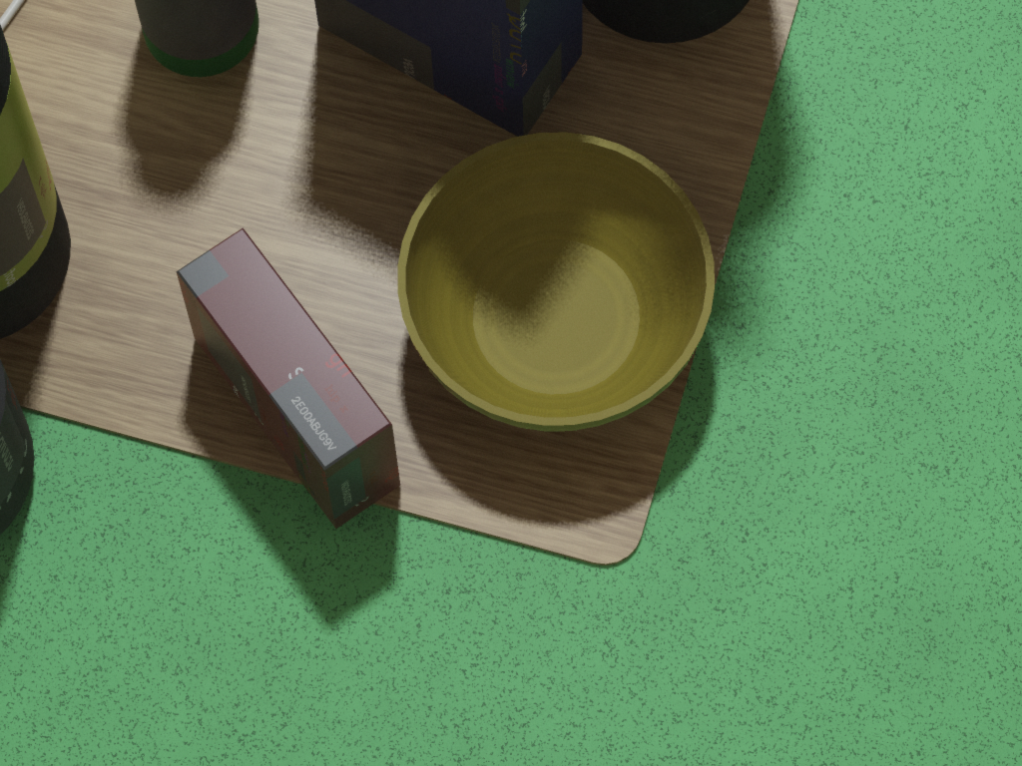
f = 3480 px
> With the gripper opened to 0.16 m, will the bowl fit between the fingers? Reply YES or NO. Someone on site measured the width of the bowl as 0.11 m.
YES.
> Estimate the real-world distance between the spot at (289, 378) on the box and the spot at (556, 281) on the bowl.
0.12 m.
